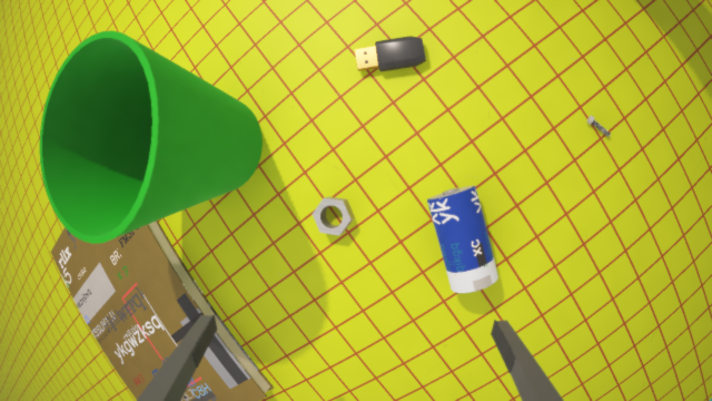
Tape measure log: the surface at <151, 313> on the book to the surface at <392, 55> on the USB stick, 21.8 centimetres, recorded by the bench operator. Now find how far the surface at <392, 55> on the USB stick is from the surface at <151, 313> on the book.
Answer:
That's given as 21.8 centimetres.
